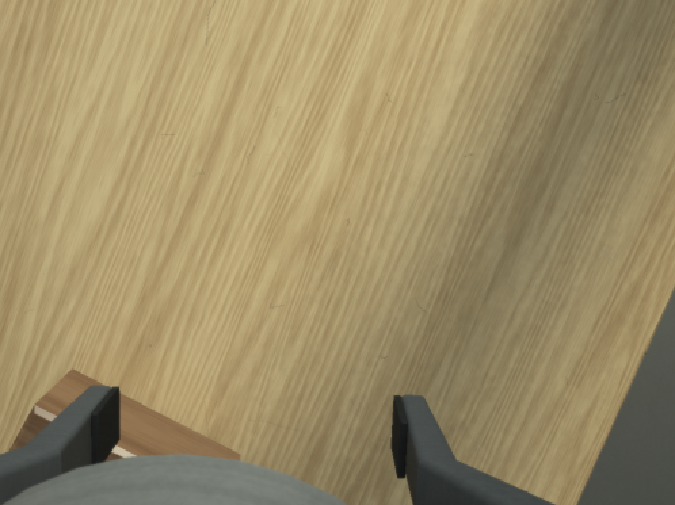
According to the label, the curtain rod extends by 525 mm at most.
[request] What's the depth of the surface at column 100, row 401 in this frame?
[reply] 137 mm
